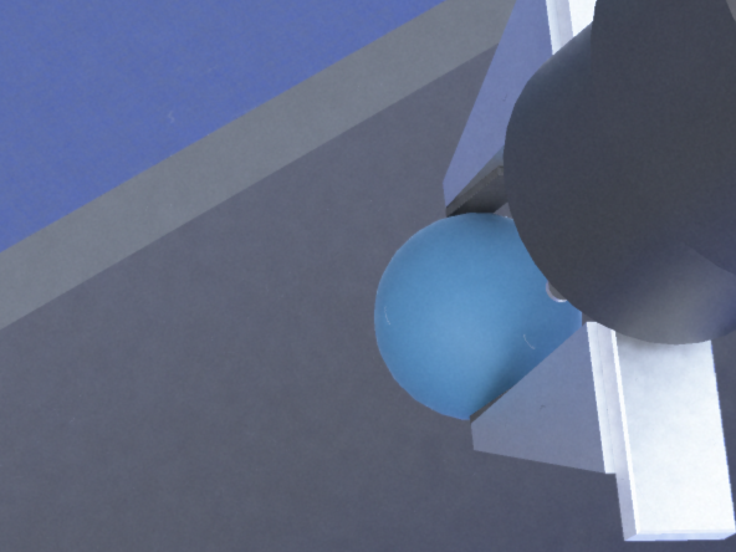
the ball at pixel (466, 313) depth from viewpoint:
27.5 inches
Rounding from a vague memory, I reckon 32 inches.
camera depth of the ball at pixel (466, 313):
27.5 inches
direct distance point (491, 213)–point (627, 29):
5.6 inches
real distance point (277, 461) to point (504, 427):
12.9 inches
